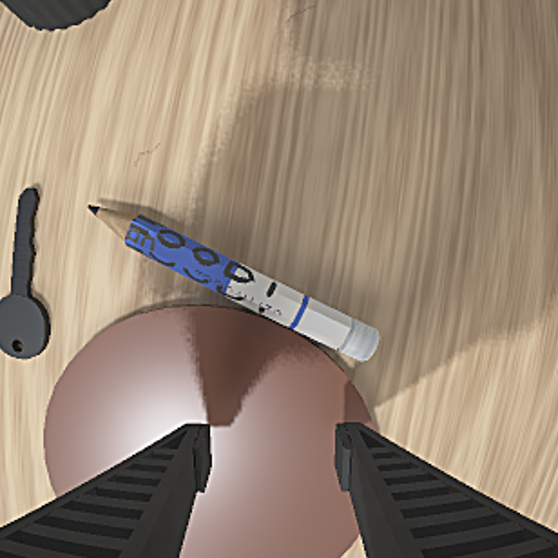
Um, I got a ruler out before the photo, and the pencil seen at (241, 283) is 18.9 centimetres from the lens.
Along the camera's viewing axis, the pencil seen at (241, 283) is 18.9 centimetres out.
